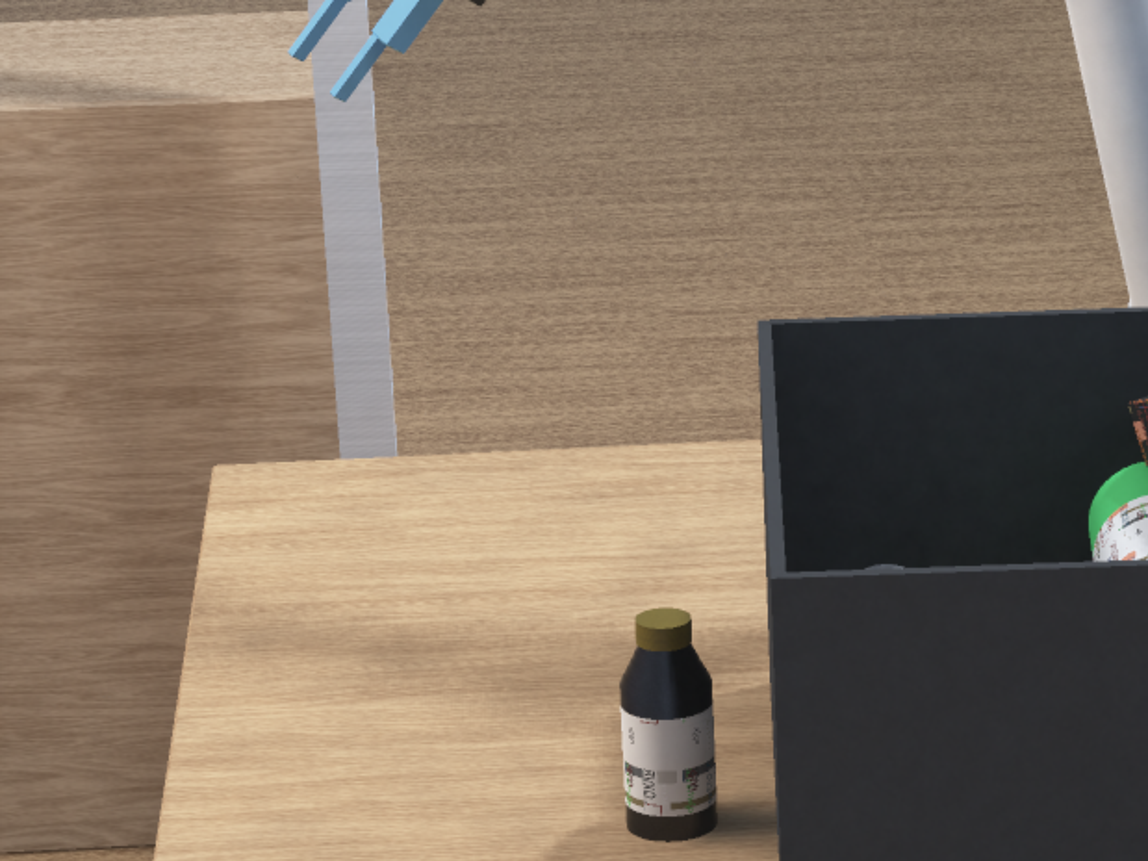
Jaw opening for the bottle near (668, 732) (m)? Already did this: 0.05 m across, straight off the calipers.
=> 0.05 m
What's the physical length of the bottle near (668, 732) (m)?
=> 0.13 m
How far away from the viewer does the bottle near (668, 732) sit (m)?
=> 2.62 m
